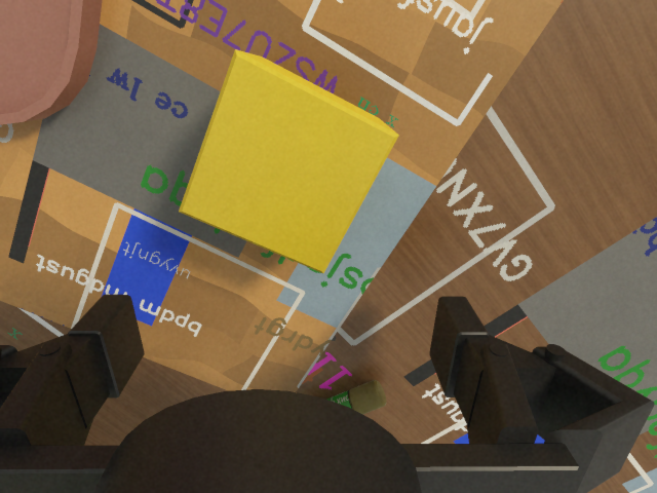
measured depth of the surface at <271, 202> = 102 millimeters.
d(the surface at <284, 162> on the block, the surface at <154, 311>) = 105 millimeters.
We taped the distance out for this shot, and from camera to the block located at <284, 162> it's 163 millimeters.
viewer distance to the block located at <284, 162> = 163 millimeters.
